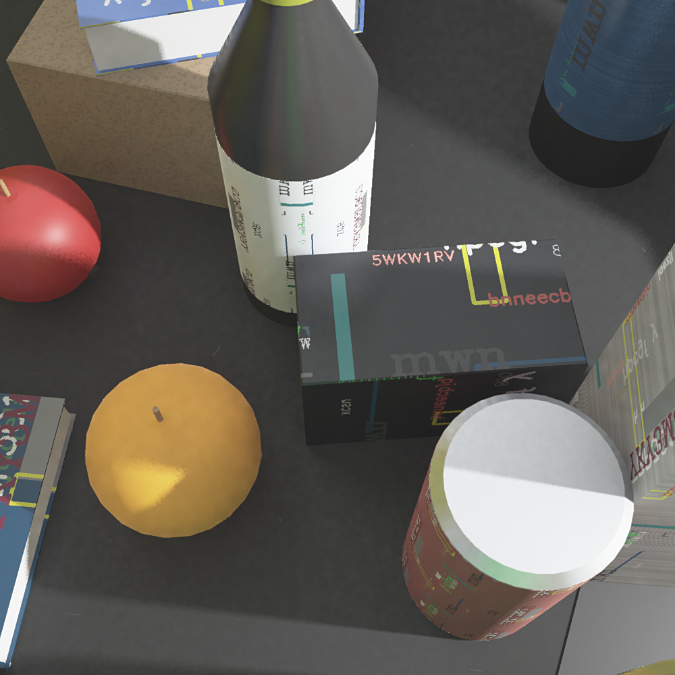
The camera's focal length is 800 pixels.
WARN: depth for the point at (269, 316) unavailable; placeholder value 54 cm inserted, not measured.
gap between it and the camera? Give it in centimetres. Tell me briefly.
Roughly 42 cm.
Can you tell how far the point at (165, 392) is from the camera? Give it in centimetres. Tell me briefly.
Estimated at 33 cm.
